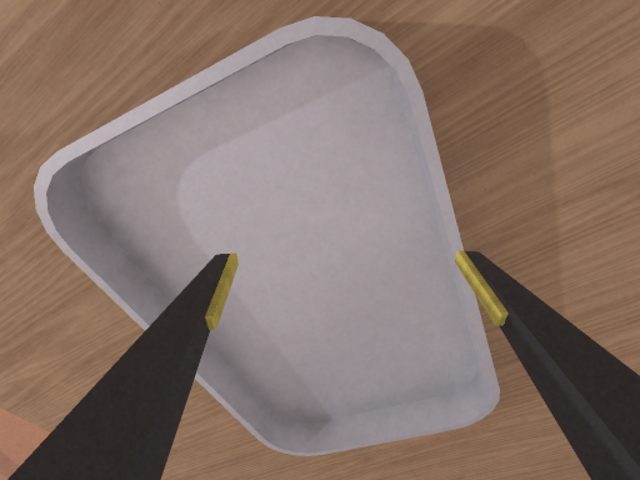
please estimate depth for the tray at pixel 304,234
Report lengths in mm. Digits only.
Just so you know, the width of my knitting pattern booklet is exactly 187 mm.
212
